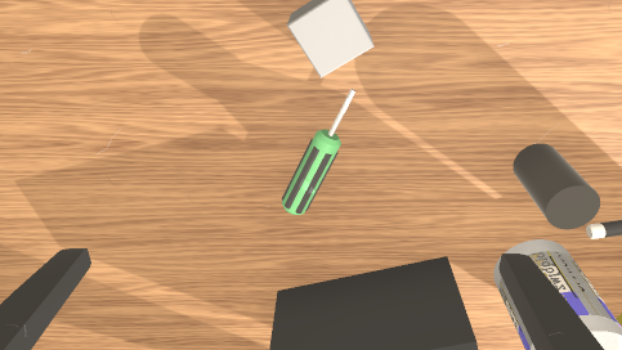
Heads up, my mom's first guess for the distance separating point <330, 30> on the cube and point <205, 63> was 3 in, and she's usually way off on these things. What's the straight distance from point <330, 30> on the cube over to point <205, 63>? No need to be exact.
4 in
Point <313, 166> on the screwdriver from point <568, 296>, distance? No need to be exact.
8 in
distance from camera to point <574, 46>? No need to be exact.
12 in
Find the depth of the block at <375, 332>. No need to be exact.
13 in
